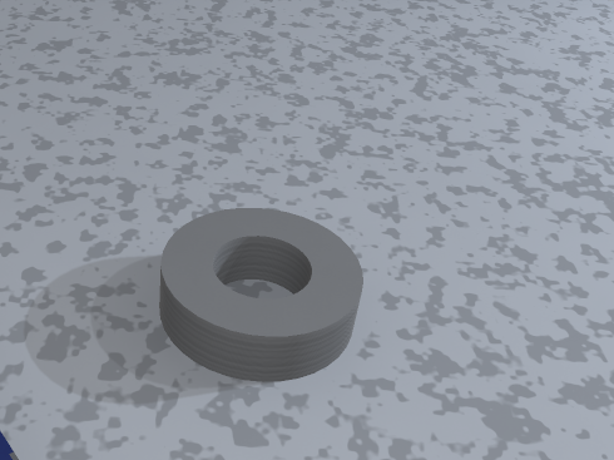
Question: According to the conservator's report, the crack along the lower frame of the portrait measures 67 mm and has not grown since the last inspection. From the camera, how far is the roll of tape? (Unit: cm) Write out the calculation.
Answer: Real span ≈ 6.1 cm
Opposite edges: (160, 278), (356, 311)
Apparent span = √((356 − 160)² + (311 − 278)²) = 199 px
Focal length ≈ 830 px
Depth = focal length × real span ÷ apparent span = 830 × 6.1 ÷ 199 = 25.4 cm
